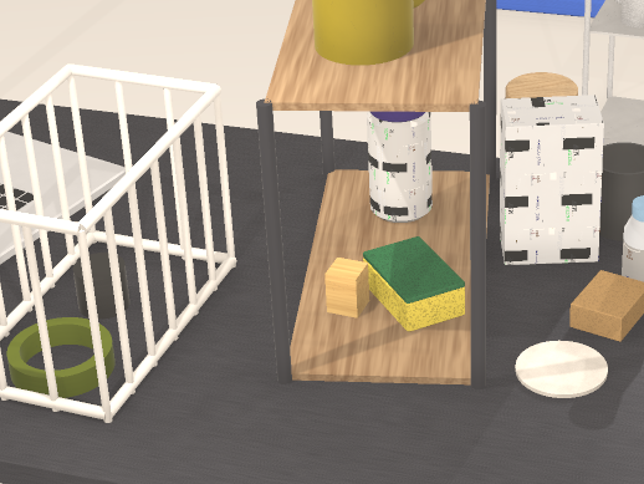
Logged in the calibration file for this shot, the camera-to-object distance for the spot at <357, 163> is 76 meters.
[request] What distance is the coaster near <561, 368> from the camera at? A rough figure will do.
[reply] 1.6 meters
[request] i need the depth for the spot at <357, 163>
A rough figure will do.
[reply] 76 meters can't be right. It looks like about 1.9 meters.
